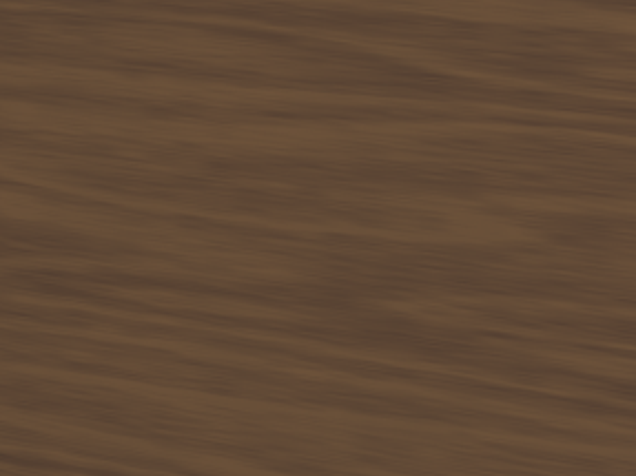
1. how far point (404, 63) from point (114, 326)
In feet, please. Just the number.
0.6
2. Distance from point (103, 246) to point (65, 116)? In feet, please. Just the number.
0.2
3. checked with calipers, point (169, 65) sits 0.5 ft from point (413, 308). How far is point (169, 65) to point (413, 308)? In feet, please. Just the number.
0.5
